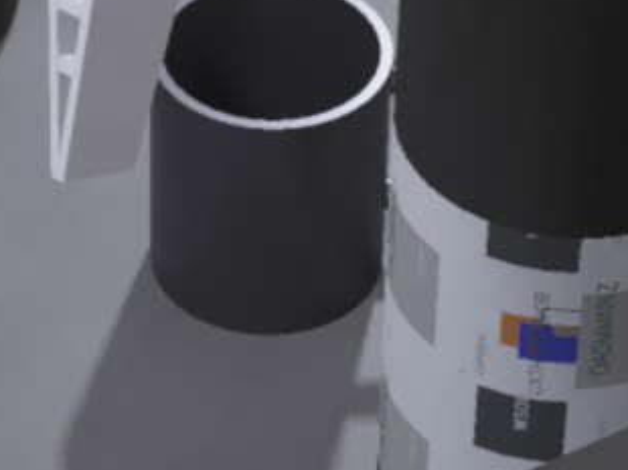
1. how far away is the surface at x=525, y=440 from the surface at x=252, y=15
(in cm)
20.5 centimeters
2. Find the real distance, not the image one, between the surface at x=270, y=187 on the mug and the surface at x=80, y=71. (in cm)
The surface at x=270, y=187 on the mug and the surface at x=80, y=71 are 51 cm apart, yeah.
51 centimeters
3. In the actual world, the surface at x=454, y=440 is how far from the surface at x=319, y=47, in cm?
18.5 centimeters
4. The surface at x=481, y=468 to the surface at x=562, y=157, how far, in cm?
11 centimeters
